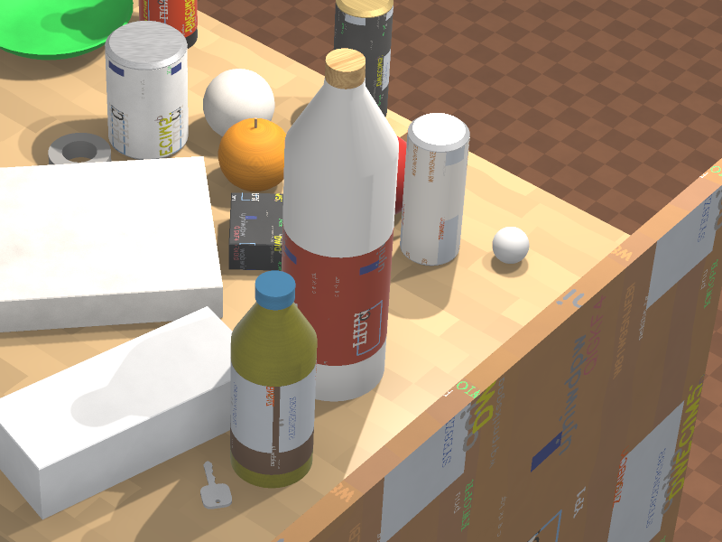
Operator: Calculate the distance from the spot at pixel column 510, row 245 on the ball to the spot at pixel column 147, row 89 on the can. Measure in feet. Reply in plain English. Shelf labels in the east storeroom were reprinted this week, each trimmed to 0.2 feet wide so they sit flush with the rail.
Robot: The segment joining the spot at pixel column 510, row 245 on the ball and the spot at pixel column 147, row 89 on the can has a length of 1.2 feet.
